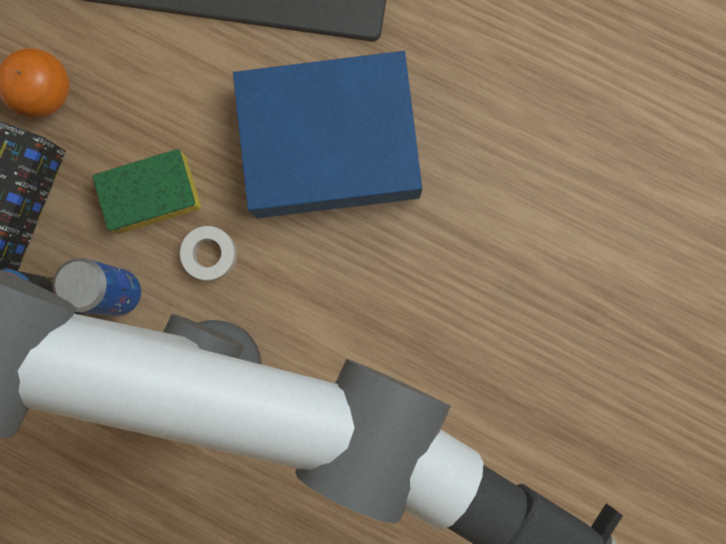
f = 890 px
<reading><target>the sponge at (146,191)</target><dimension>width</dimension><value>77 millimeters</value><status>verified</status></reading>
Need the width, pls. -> 77 millimeters wide.
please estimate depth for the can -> 961 millimeters from the camera.
